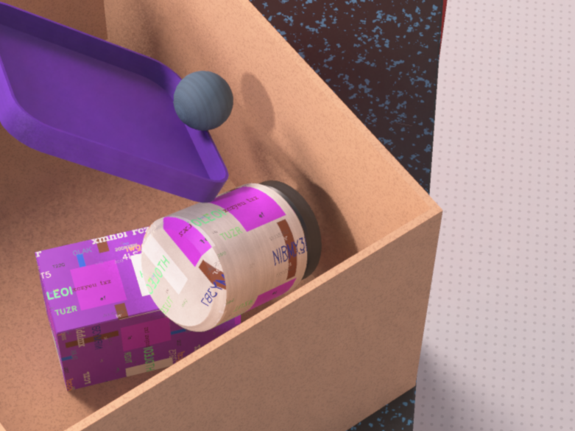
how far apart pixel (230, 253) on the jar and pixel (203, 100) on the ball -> roughly 0.111 metres
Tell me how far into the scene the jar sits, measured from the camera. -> 1.115 metres, roughly.
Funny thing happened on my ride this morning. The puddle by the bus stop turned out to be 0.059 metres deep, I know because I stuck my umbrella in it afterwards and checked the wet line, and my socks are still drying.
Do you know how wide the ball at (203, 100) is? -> Around 0.039 metres across.
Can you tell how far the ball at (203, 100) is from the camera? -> Around 1.154 metres.
